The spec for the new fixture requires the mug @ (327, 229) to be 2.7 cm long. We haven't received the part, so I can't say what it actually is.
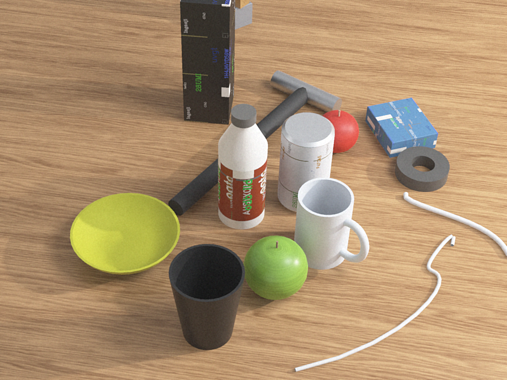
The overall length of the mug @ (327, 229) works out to 11.1 cm.
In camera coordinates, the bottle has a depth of 110.8 cm.
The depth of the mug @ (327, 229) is 108.5 cm.
